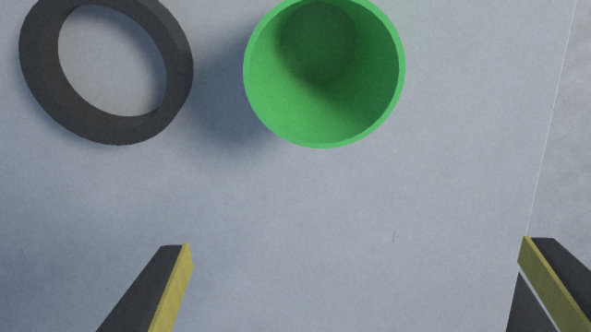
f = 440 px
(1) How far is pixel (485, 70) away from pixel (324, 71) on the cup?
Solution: About 104 mm.
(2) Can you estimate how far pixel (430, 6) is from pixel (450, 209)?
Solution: About 151 mm.
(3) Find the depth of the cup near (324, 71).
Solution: About 279 mm.
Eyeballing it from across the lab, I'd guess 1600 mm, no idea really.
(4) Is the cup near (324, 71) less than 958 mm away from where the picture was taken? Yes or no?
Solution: Yes.
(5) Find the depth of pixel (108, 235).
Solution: About 348 mm.
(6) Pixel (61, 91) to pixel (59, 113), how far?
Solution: About 15 mm.
